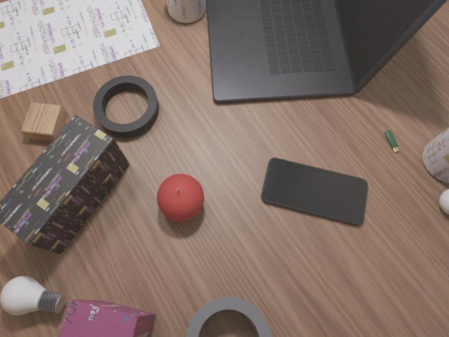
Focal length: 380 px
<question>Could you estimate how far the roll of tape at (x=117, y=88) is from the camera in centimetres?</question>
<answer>63.1 cm from the camera.</answer>
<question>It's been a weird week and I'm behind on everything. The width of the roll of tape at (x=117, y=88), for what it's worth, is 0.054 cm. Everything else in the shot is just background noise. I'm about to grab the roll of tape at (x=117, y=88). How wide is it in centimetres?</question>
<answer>About 10.2 cm, going by the photo. Is 0.054 cm a typo?</answer>
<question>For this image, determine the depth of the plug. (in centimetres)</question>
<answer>The depth is 59.6 cm.</answer>
